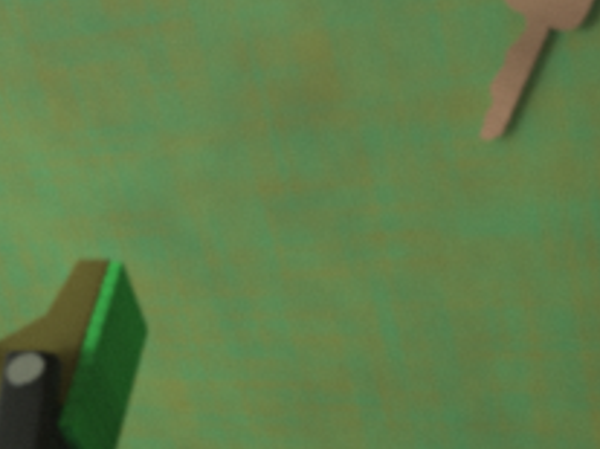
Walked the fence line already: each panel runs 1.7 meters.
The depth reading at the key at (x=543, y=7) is 0.197 meters.
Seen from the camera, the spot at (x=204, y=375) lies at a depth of 0.296 meters.
